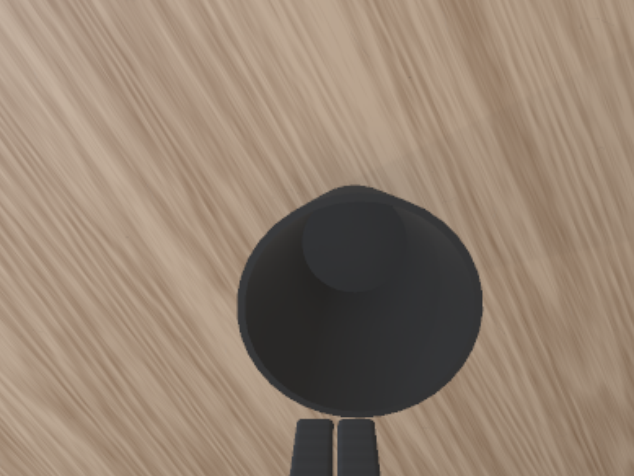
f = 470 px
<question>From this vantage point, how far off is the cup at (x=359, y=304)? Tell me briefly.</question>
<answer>It's 252 millimetres away.</answer>
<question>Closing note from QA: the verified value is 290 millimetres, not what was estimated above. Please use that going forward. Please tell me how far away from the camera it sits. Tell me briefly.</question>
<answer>290 millimetres from the camera.</answer>
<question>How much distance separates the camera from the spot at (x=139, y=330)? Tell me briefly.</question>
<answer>325 millimetres from the camera.</answer>
